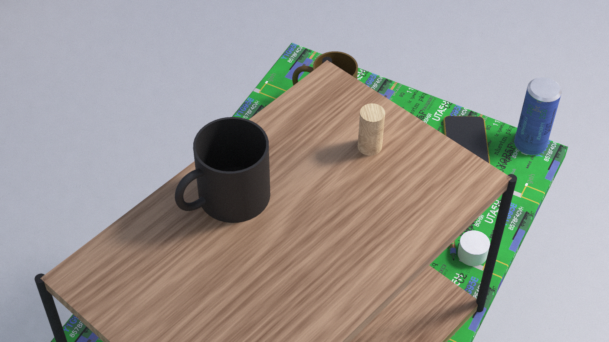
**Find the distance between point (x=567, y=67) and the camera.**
~10 ft

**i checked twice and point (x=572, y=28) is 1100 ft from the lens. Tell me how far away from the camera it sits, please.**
That 1100 ft doesn't fit this picture. I'd estimate 10.4 ft.

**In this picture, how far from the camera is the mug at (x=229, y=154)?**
~4.1 ft

